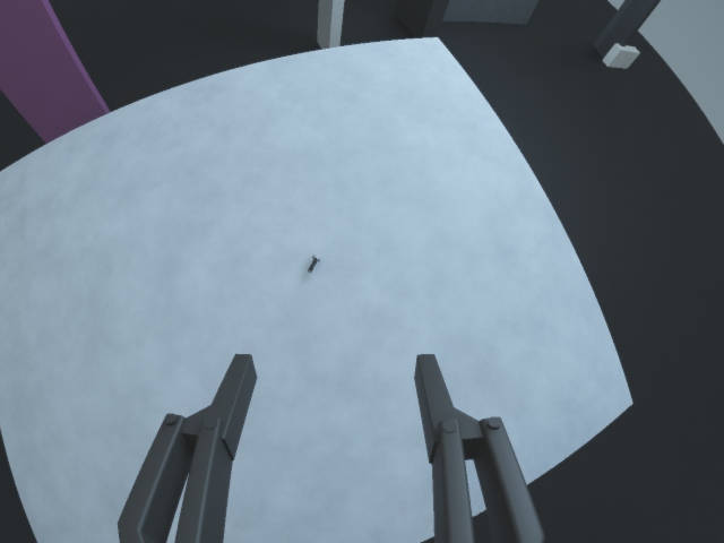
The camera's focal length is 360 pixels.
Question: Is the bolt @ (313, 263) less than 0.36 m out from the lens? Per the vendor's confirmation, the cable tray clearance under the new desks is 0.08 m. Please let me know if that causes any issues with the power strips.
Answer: No.

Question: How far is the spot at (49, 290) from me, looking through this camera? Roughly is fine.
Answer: Approx. 0.38 m.

